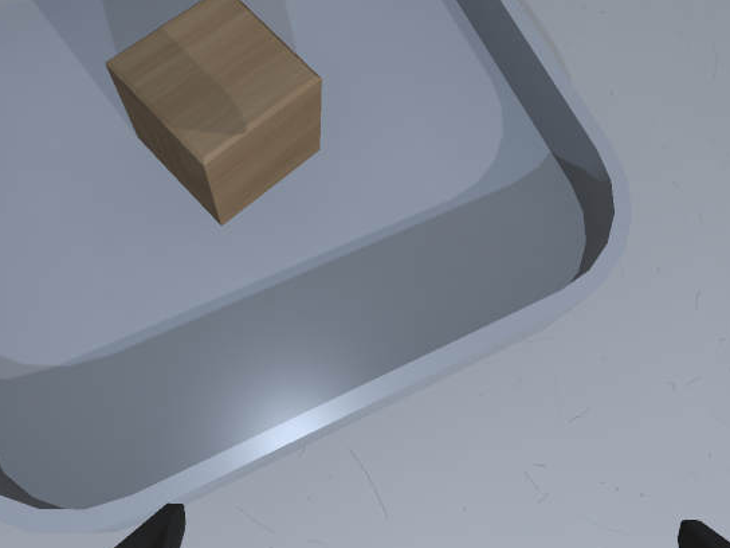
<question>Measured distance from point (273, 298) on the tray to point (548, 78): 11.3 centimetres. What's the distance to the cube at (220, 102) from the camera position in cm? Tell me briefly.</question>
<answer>The depth is 18.9 centimetres.</answer>
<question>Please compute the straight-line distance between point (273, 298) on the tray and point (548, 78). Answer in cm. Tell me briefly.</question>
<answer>That's given as 11.3 centimetres.</answer>
